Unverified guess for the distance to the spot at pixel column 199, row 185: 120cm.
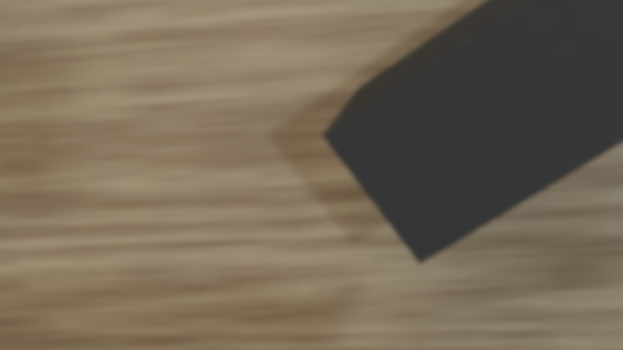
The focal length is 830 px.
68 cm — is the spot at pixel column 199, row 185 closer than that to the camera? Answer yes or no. yes
